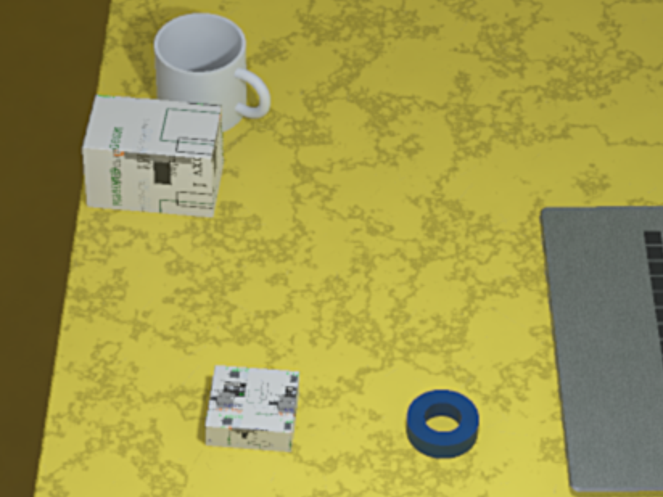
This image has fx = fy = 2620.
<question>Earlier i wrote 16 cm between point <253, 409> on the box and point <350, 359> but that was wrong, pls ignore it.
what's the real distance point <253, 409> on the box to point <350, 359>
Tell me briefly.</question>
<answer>Going straight from point <253, 409> on the box to point <350, 359> covers 12 cm.</answer>
